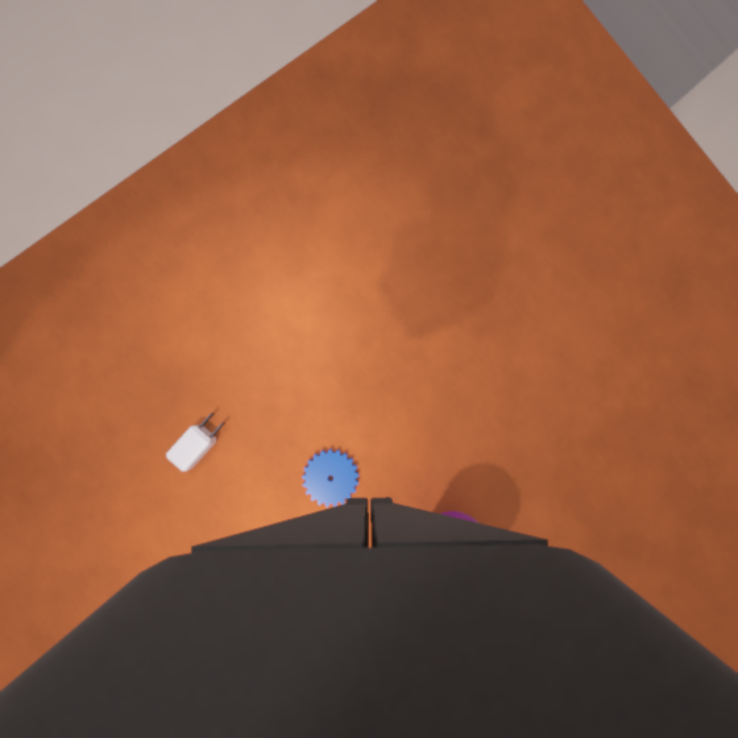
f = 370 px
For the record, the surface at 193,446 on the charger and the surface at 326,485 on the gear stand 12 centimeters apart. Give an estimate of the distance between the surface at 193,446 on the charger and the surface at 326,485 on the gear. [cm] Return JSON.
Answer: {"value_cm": 12}
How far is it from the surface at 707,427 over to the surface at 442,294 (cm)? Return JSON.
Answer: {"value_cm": 28}
